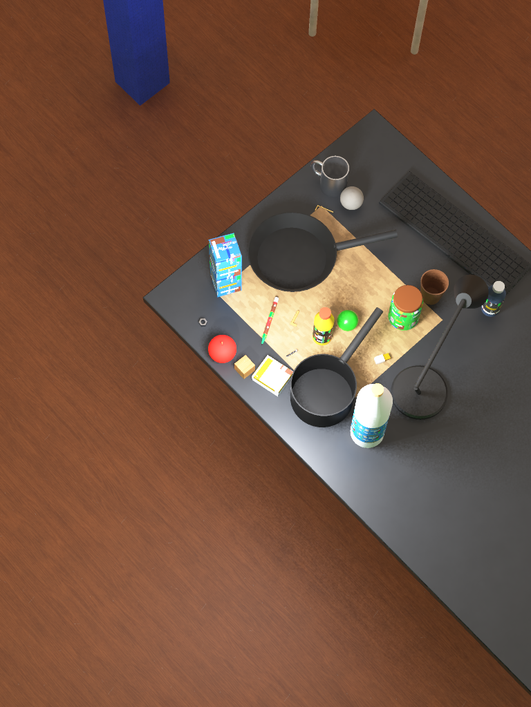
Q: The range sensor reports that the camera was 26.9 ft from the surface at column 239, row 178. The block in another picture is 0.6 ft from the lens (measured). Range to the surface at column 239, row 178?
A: 26.9 ft
